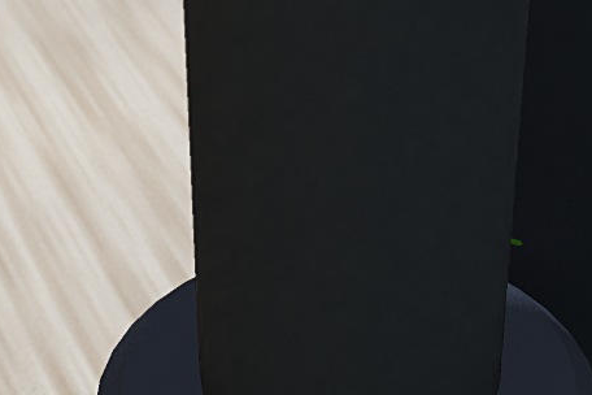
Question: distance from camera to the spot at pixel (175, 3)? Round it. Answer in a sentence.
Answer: In camera coordinates, the spot at pixel (175, 3) has a depth of 42 centimeters.

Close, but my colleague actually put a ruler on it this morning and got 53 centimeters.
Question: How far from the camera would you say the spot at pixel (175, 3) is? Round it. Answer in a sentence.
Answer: The camera depth at the spot at pixel (175, 3) is 53 centimeters.

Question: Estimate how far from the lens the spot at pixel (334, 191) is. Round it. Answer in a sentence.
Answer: The distance from the camera to the spot at pixel (334, 191) is 28 centimeters.

